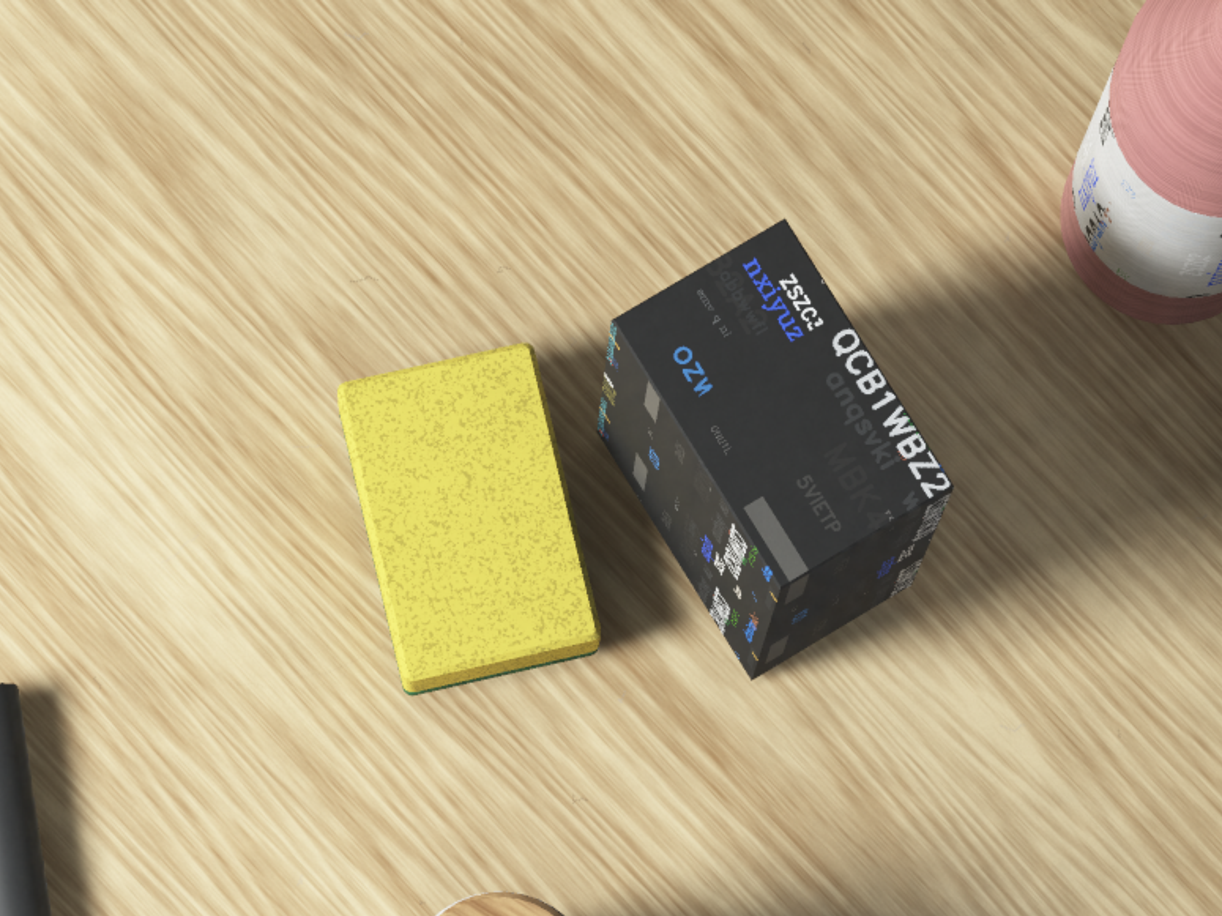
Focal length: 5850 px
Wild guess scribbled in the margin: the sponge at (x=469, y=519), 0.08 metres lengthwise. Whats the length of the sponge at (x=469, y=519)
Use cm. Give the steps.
Distance ≈ 196.3 cm
Opposite edges: (433, 363), (505, 673)
Span in pixels = sqrt((505 - 433)^2 + (673 - 363)^2) = 318 px
Real span = distance * span in pixels / focal length = 196.3 * 318 / 5850 = 10.7 cm
